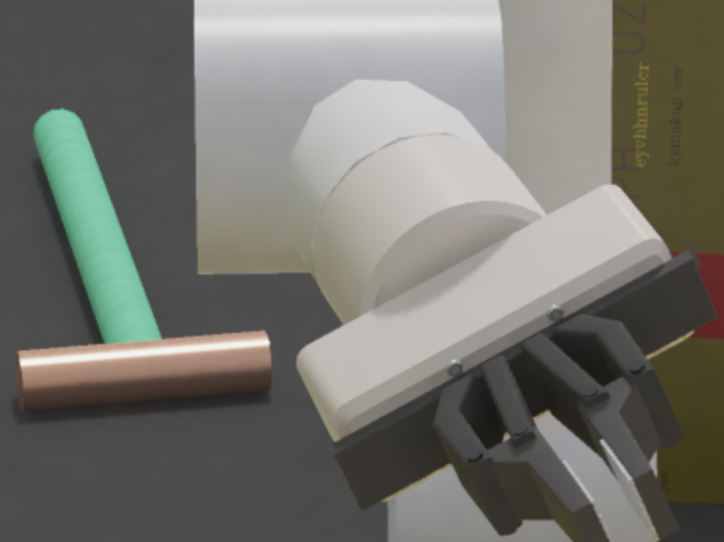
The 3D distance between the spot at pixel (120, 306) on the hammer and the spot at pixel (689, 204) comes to 0.3 m.
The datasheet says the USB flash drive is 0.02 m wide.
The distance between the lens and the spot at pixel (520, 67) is 1.8 m.
